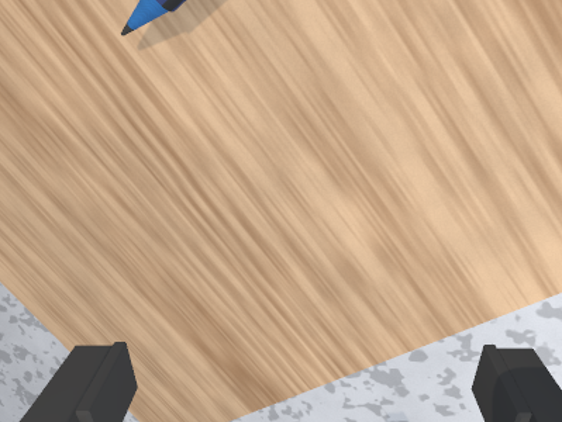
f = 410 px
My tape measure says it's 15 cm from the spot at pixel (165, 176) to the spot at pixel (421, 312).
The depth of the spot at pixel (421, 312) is 20.7 cm.
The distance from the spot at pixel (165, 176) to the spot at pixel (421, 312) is 15 cm.
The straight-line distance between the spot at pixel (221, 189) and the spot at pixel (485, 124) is 12.6 cm.
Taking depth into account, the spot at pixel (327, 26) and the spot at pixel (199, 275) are 14.9 cm apart.
